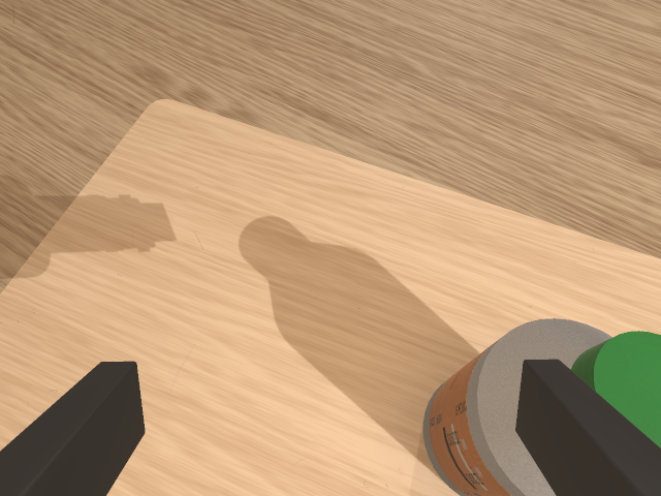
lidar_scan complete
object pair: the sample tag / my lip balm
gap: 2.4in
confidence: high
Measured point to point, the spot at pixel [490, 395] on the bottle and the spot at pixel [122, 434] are 4.3in apart.
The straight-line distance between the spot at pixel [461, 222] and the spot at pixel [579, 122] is 5in.
